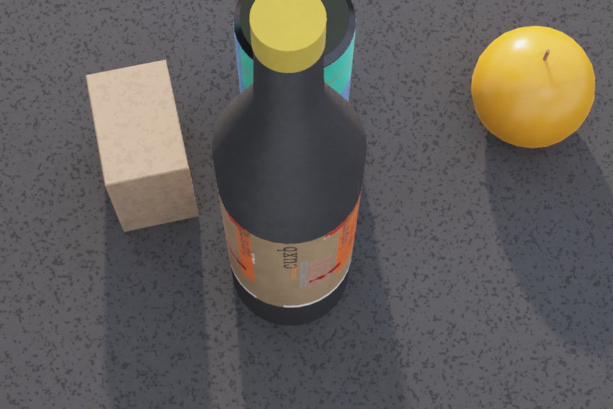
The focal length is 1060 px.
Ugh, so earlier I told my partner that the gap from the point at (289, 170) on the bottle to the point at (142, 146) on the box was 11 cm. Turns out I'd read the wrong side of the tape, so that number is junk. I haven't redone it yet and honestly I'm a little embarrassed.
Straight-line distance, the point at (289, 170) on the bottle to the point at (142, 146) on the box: 18.1 cm.
